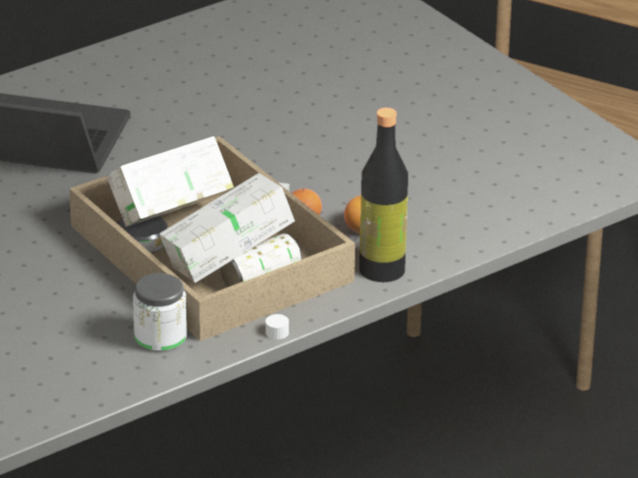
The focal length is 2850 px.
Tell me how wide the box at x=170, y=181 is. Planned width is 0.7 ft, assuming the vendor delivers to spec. 0.3 ft
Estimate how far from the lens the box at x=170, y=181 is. 15.5 ft
